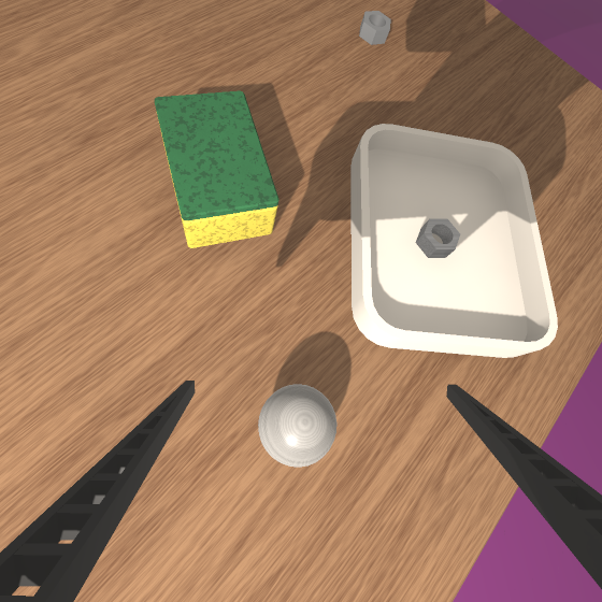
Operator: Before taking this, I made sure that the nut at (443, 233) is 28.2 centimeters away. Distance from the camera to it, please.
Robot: 28.2 centimeters, as you mentioned.
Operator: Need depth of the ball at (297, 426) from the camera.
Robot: 18.3 centimeters from the camera.
